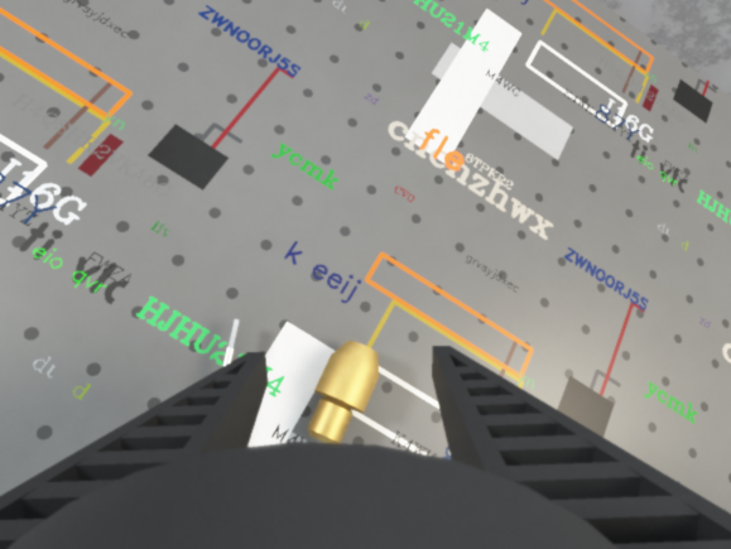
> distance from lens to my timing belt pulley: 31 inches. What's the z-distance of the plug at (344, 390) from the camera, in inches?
6.2 inches.
